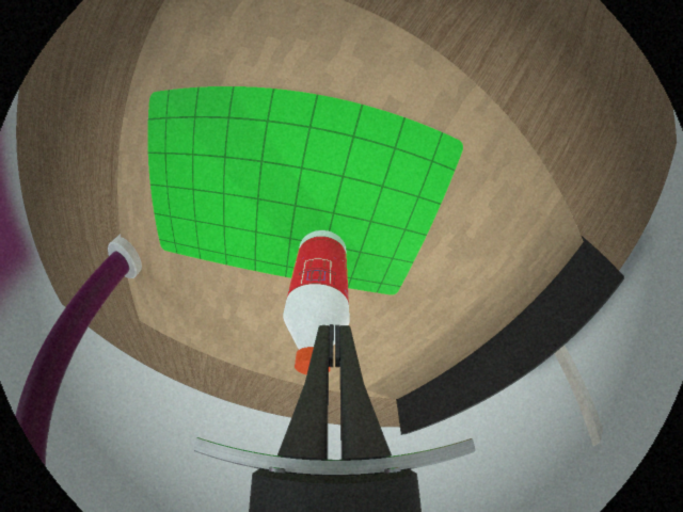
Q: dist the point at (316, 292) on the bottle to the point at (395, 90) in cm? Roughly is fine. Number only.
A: 23
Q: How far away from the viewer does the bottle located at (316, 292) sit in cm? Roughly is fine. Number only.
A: 20
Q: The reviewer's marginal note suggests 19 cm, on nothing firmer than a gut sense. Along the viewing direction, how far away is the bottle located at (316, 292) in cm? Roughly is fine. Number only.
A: 20
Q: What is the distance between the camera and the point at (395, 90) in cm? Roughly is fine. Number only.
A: 20
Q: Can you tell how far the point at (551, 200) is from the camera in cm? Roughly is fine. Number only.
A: 26
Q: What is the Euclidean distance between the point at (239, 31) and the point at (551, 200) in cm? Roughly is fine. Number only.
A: 51
